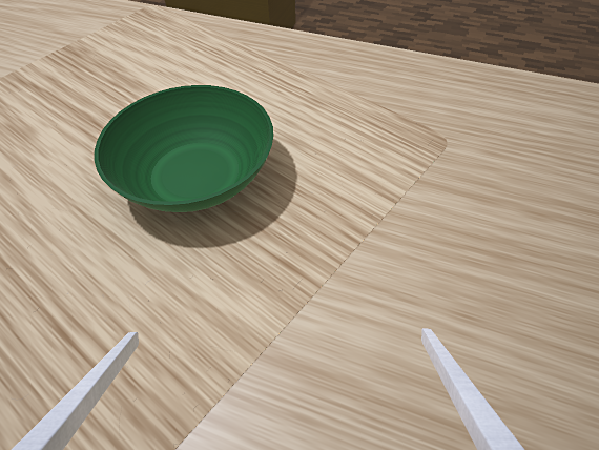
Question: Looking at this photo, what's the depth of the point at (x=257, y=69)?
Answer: 46.7 centimetres

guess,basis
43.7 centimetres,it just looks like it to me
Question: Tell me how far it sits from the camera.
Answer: 46.7 centimetres

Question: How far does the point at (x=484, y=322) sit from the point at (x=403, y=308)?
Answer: 5.2 centimetres

